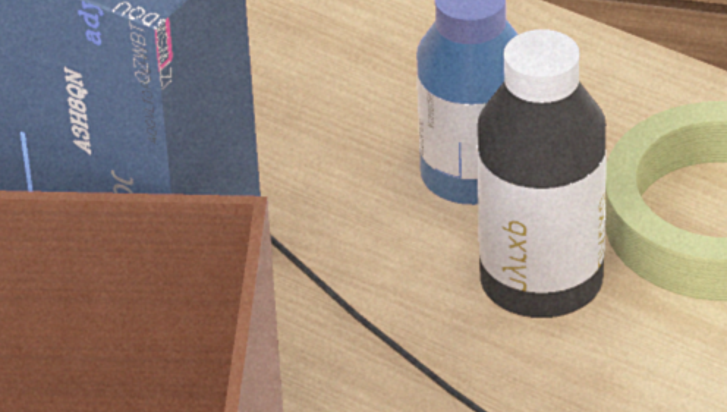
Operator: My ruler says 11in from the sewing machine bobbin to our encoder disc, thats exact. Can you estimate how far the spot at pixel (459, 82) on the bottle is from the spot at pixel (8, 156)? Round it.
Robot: 11in
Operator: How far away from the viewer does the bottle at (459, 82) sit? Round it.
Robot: 55in
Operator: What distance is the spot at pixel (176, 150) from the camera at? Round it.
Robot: 44in
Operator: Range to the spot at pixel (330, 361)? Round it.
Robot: 54in
